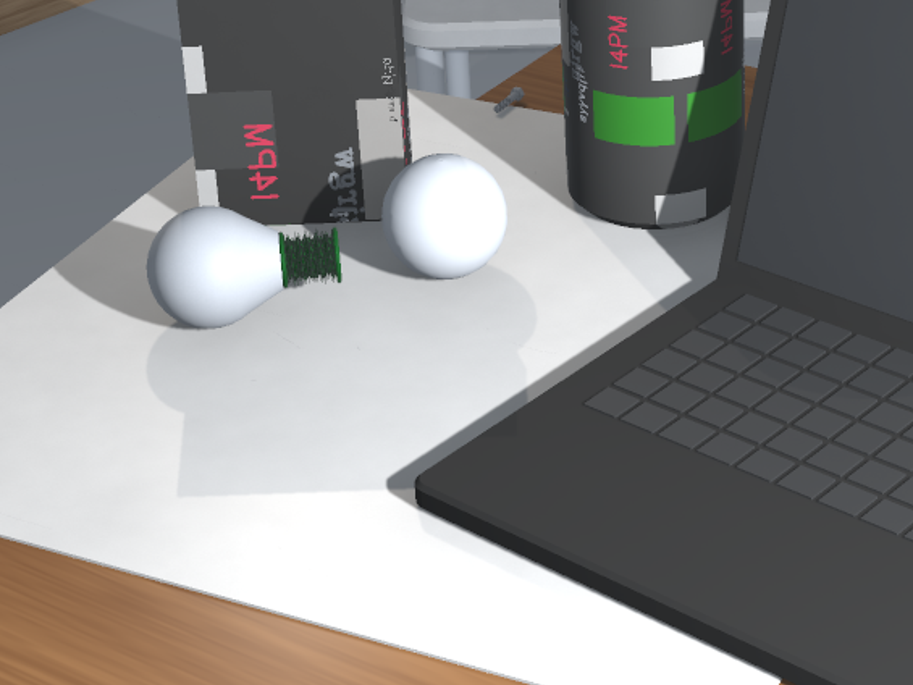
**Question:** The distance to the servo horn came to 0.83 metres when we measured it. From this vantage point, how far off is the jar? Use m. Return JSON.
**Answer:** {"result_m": 1.176}

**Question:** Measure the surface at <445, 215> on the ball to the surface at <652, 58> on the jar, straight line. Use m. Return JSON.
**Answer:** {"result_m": 0.118}

